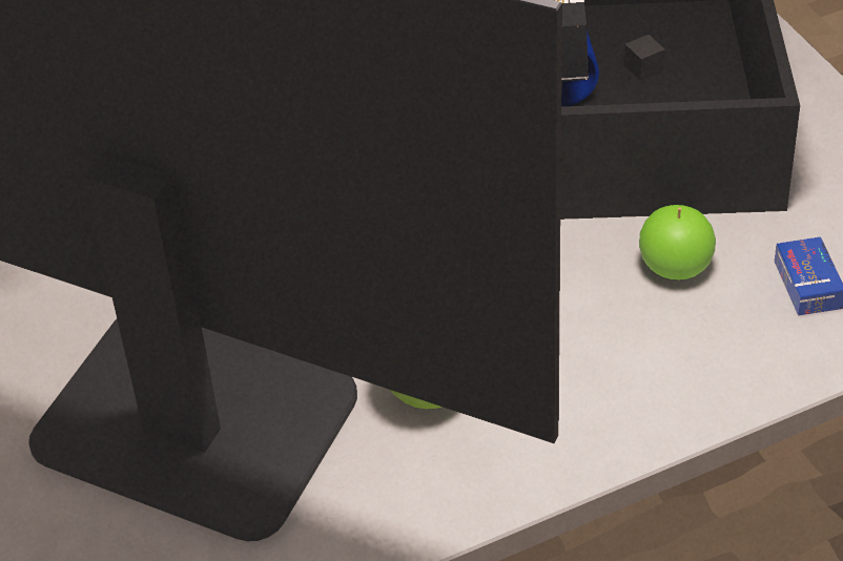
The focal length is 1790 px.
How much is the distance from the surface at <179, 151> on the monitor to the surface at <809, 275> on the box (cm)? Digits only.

55.4

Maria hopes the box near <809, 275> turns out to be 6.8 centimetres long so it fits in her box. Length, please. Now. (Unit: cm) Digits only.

6.5

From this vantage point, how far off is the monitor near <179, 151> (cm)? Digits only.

118.4

